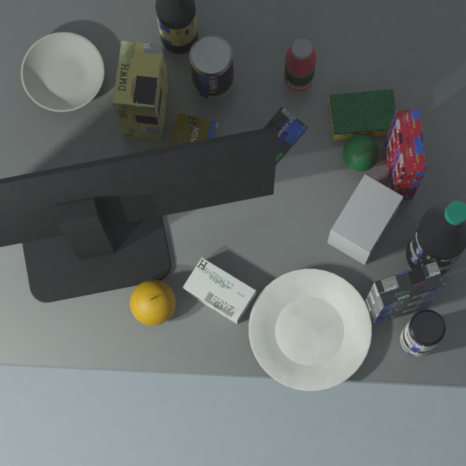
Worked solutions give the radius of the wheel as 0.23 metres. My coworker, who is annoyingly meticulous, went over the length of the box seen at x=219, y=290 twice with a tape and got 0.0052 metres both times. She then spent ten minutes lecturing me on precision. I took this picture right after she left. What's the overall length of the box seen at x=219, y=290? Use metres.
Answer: I think there's been a mix-up: it looks like 0.1 metres, not 0.0052 metres.
